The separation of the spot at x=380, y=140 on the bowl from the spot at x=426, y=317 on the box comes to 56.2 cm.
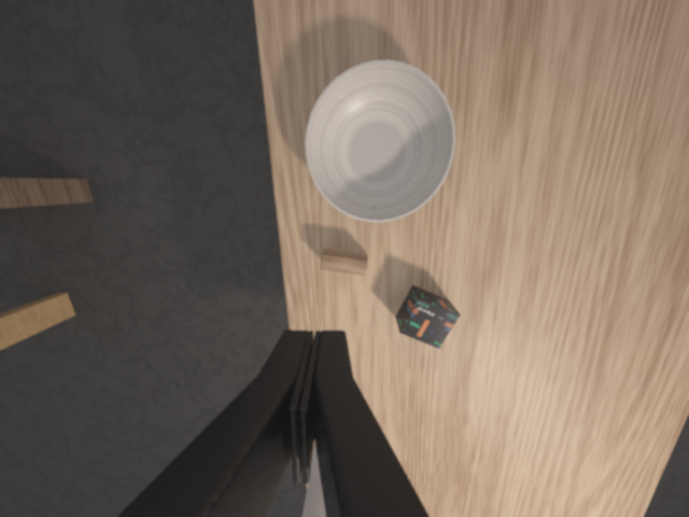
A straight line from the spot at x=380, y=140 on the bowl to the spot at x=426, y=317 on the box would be 56.2 cm long.
